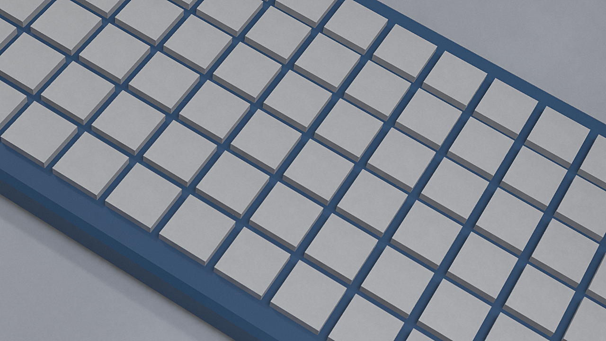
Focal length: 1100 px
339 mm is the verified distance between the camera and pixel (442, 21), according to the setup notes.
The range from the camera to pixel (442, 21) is 339 mm.
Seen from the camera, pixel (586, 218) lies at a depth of 290 mm.
